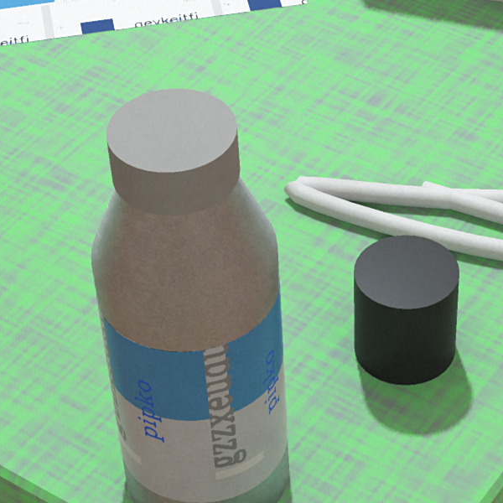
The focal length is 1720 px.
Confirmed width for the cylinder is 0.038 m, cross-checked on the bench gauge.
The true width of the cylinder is 0.038 m.
